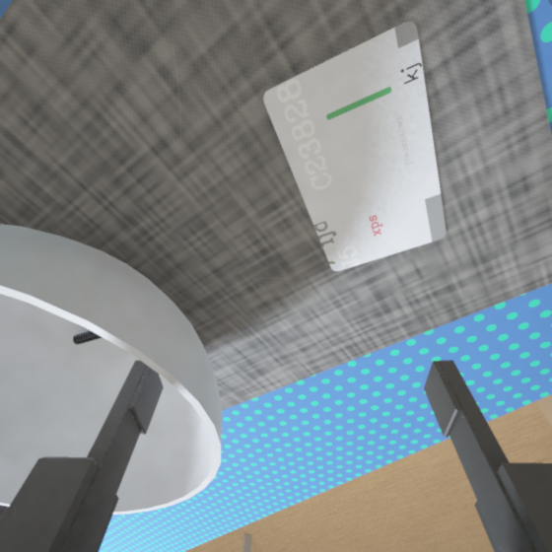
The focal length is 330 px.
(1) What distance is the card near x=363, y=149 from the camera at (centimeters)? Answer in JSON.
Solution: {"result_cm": 12.7}
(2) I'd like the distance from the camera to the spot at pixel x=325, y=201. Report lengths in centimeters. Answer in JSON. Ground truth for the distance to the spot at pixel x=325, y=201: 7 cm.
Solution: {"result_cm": 7}
